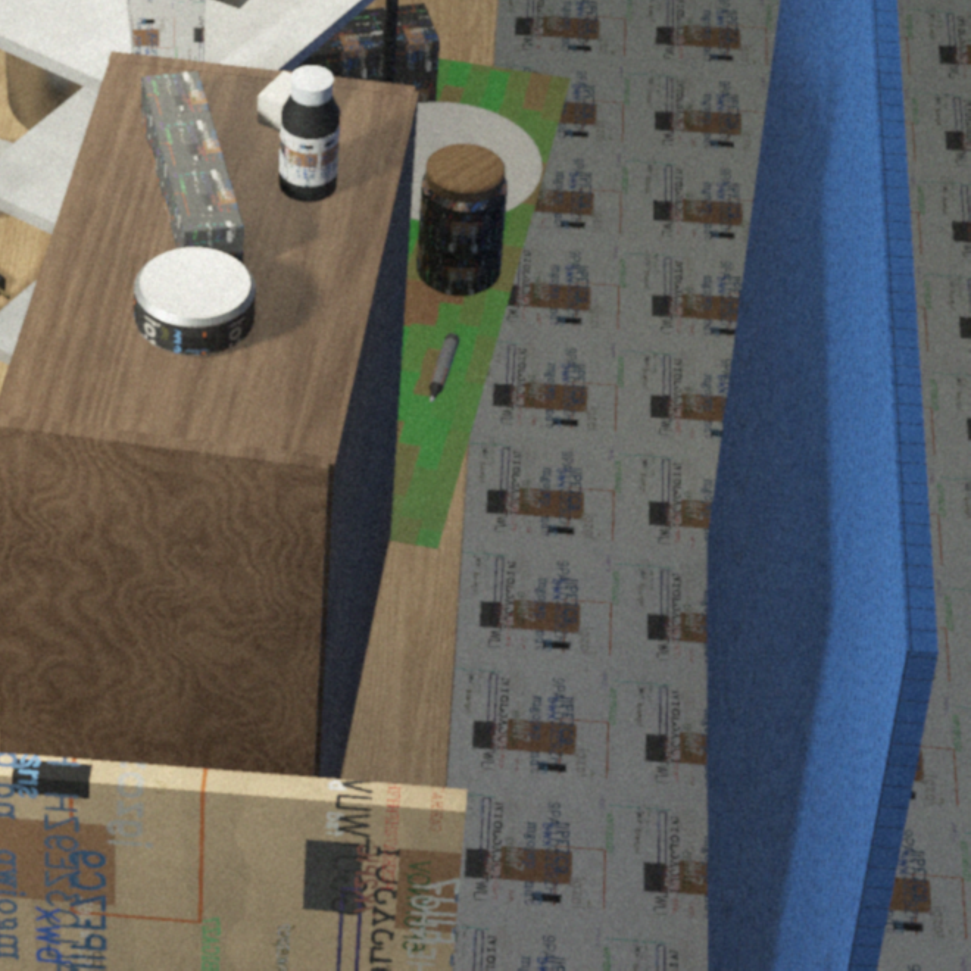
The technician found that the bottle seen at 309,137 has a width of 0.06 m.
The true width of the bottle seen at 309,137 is 0.06 m.
